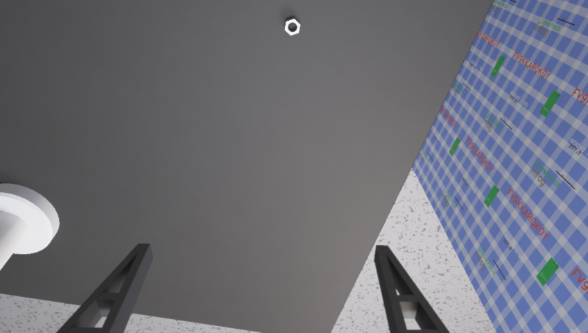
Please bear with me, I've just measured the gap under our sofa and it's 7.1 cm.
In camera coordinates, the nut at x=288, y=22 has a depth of 37.5 cm.
